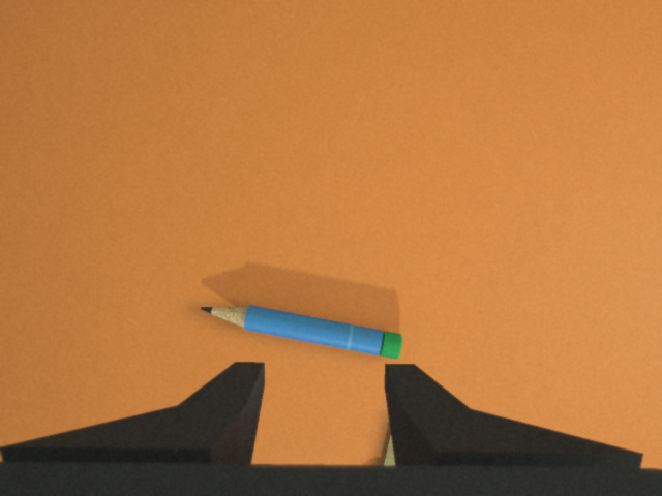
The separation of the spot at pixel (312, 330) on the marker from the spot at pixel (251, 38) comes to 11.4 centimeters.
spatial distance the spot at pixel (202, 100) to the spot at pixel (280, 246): 6.4 centimeters
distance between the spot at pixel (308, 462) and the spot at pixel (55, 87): 17.3 centimeters
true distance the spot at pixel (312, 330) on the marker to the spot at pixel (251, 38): 11.4 centimeters
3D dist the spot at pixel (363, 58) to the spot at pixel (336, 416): 13.6 centimeters
